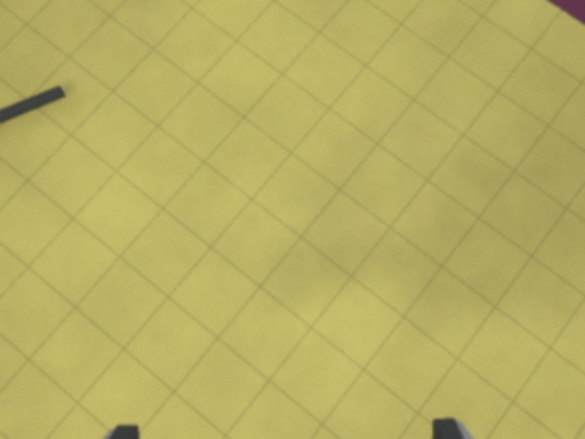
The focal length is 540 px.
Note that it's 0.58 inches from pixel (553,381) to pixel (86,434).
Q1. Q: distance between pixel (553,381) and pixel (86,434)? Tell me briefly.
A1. Roughly 8 inches. The 0.58 inches figure must have the wrong number or unit.

